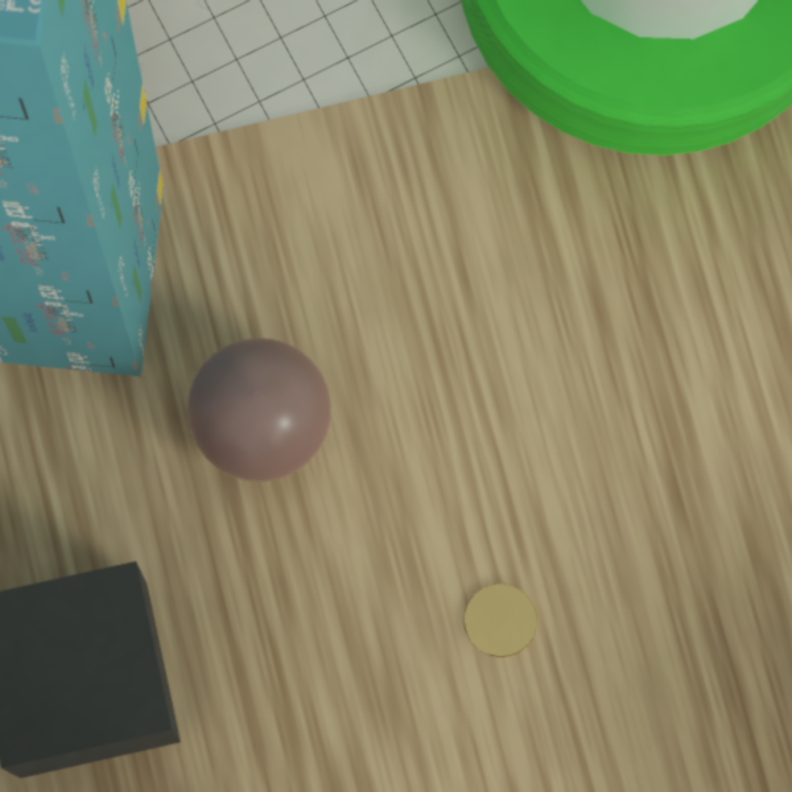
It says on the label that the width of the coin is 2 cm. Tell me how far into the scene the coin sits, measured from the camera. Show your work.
Physical size: about 2.0 cm (given)
Endpoints: (463, 620), (536, 620)
Apparent size = 536 - 463 = 73 px
Focal length: about 2530 px
Depth = focal length * physical size / apparent size = 2530 * 2.0 / 73 = 69.3 cm
